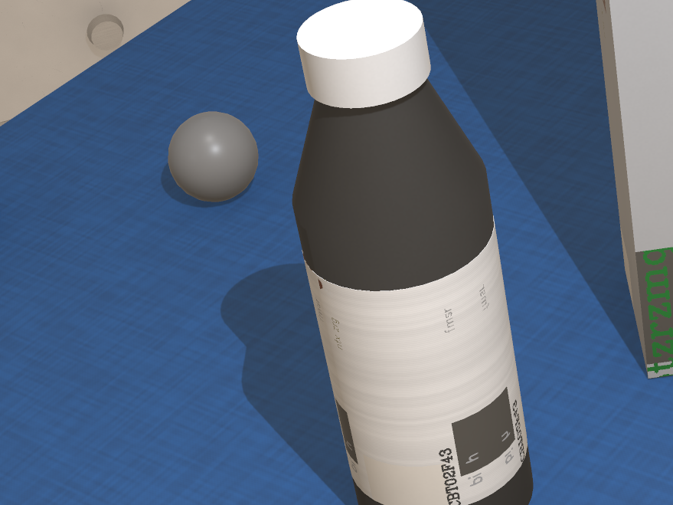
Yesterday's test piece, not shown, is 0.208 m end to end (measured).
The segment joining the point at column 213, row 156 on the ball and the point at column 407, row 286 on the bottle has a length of 0.206 m.
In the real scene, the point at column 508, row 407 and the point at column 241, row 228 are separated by 0.185 m, point to point.
